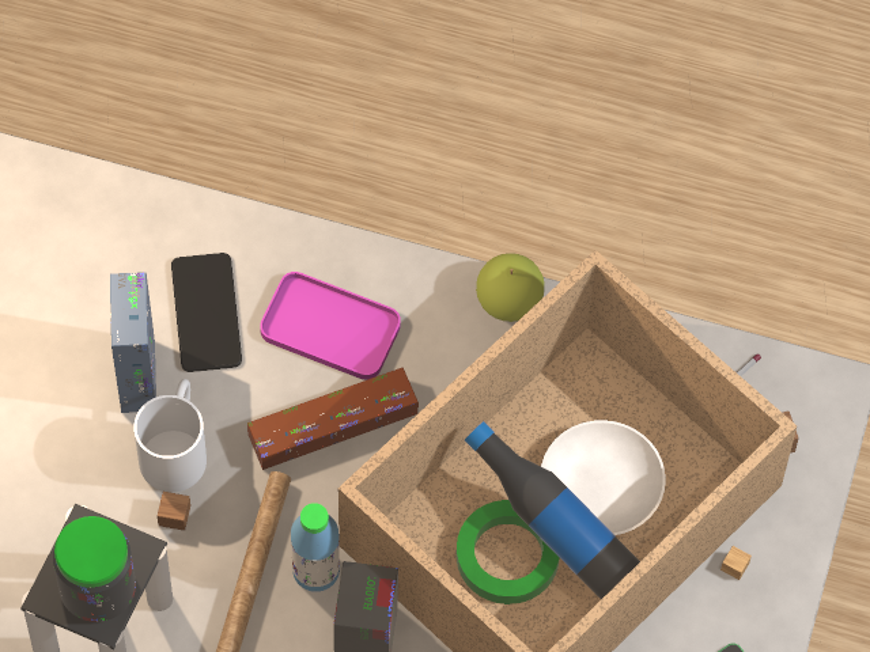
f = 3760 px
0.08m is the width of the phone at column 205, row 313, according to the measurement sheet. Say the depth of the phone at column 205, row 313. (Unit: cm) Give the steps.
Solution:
Actual size = 8.0 cm (as stated)
Opposite edges: (177, 315), (235, 309)
Apparent size = √((235 − 177)² + (315 − 309)²) = 58 px
Depth = focal length × actual size / apparent size = 3760 × 8.0 / 58 = 518.6 cm
